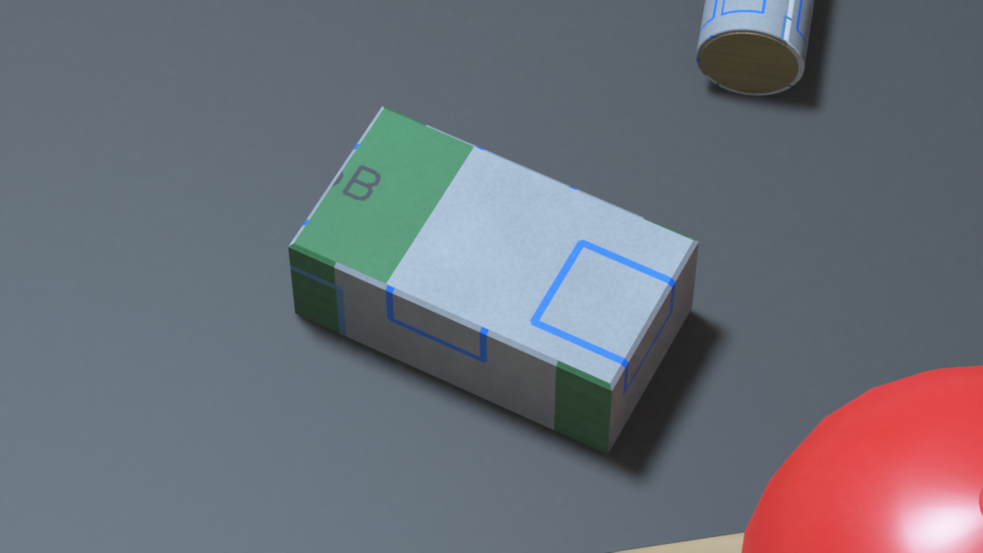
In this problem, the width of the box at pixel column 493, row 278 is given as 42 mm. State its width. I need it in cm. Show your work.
Real span ~ 4.2 cm (given)
No estimate is needed, so the answer is 4.2 cm.
